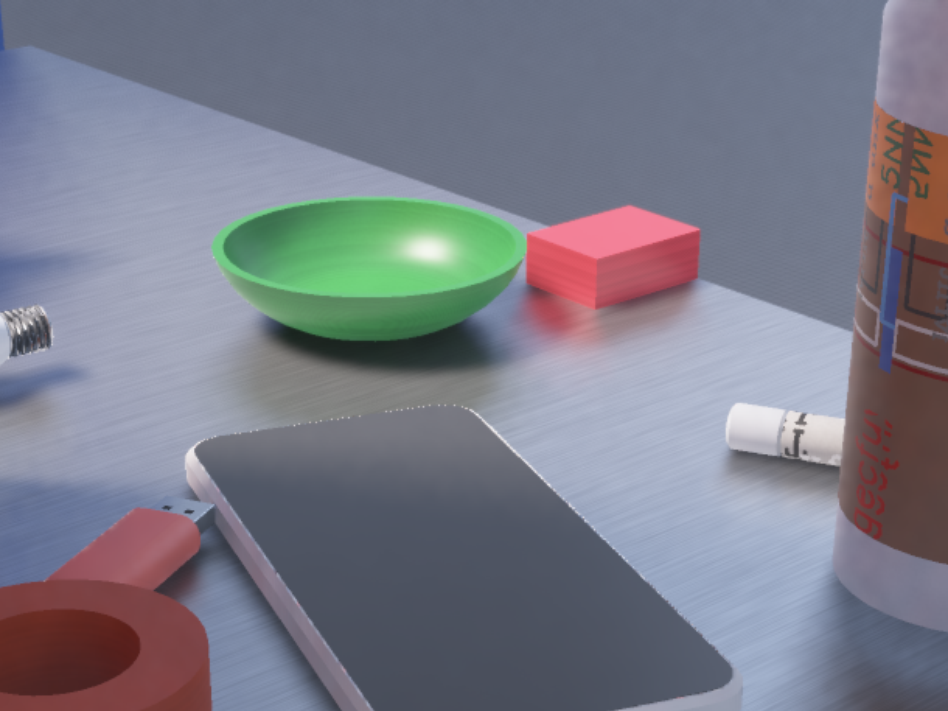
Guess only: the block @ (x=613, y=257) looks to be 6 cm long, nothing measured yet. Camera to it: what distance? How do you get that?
Physical span ≈ 5.1 cm
Endpoints: (525, 281), (699, 234)
Apparent span = √((699 - 525)² + (281 - 234)²) = 180 px
Focal length ≈ 2180 px
Depth = focal length × physical span / apparent span = 2180 × 5.1 / 180 = 61.8 cm
